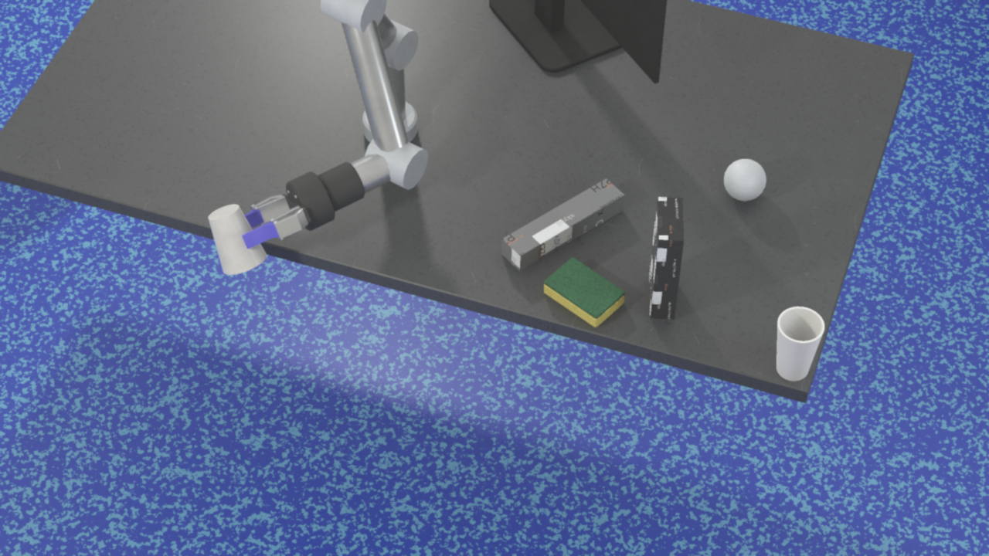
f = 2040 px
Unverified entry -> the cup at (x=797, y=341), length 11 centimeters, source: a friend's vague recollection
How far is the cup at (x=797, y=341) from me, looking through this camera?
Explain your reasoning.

Real span ≈ 10.9 cm
Edges: (799, 379), (801, 307)
Span in pixels = √((801 - 799)² + (379 - 307)²) = 72 px
Distance from the camera = focal length · real span / span in pixels = 2040 · 10.9 / 72 = 308.8 cm
